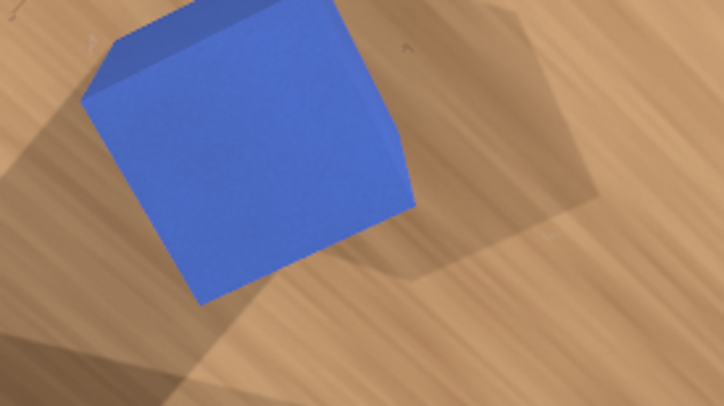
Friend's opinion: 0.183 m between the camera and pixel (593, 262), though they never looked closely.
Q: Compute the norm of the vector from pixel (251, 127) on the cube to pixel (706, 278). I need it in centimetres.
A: around 10.5 centimetres
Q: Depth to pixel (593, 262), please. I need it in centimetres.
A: around 25.1 centimetres
